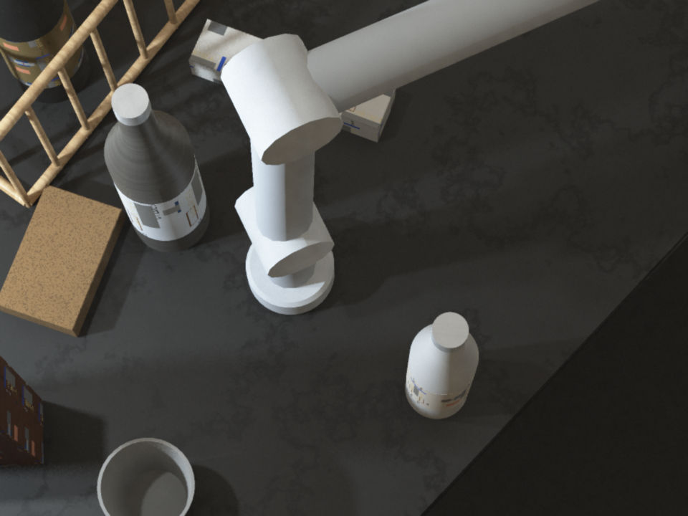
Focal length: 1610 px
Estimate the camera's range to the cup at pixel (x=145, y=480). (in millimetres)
I'd say 1507 mm.
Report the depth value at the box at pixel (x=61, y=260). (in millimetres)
That's 1541 mm.
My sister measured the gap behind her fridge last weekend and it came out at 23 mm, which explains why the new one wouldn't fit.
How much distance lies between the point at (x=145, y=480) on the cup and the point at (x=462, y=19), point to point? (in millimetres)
Somewhere around 580 mm.
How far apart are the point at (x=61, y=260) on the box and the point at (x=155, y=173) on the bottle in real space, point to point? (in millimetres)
209 mm
